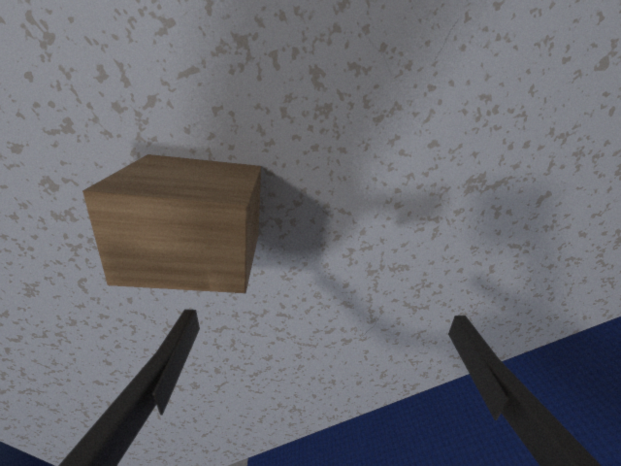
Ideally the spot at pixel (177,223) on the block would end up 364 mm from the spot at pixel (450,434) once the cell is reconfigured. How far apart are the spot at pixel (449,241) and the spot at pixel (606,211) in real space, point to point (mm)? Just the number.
111
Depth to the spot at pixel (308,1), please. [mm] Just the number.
142
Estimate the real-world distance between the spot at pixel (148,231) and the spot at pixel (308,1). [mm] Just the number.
133
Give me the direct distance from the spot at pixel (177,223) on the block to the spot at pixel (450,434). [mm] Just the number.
533
